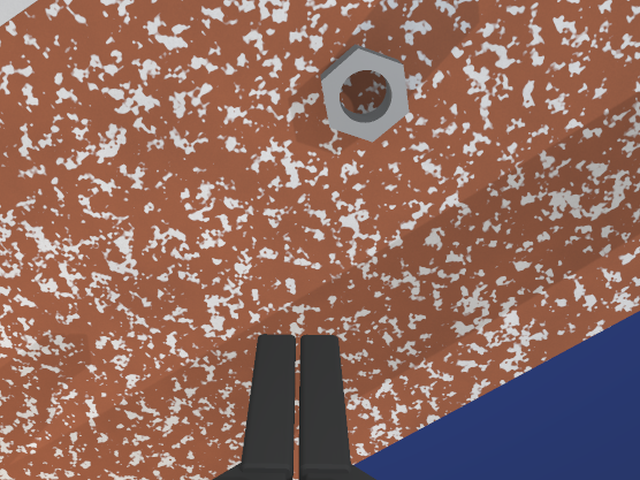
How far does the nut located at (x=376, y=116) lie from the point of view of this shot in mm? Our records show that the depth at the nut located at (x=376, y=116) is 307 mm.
307 mm
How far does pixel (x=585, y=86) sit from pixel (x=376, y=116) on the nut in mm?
122 mm
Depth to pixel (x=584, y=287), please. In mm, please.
375 mm
